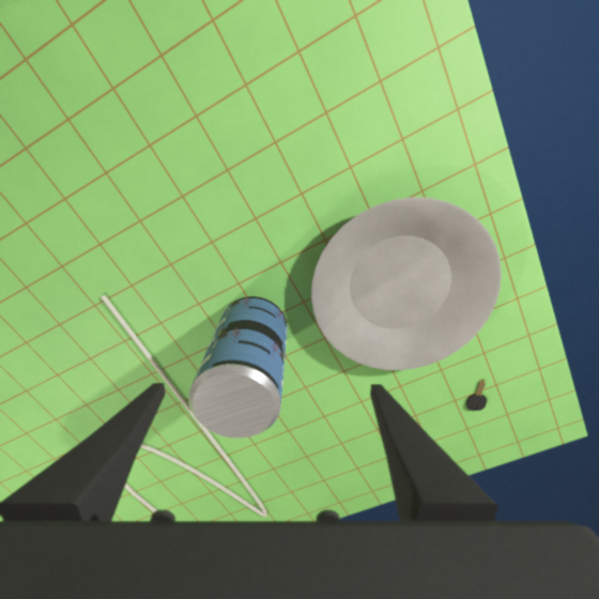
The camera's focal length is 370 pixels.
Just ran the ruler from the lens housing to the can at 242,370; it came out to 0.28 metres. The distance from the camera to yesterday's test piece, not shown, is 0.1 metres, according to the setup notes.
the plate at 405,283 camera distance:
0.39 metres
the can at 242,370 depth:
0.28 metres
